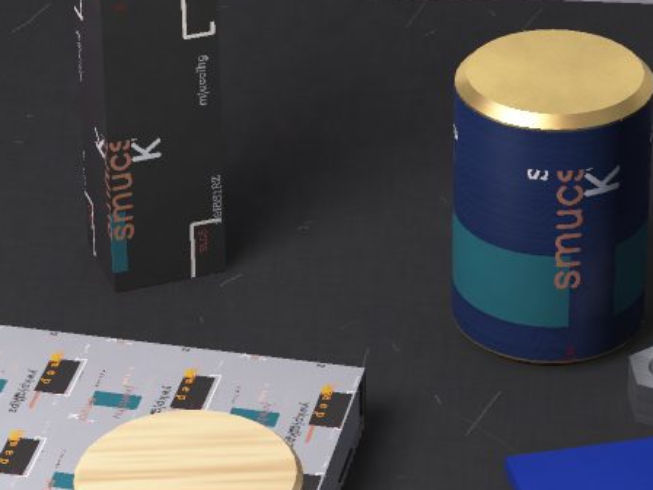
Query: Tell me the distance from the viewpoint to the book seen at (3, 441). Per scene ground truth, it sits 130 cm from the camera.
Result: 130 cm
